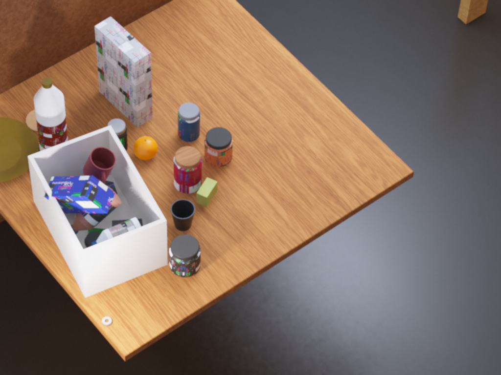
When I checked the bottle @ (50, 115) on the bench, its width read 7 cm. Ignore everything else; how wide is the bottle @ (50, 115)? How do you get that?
Physical size = 7.0 cm (your figure)
There's nothing to calculate: the width is 7.0 cm.
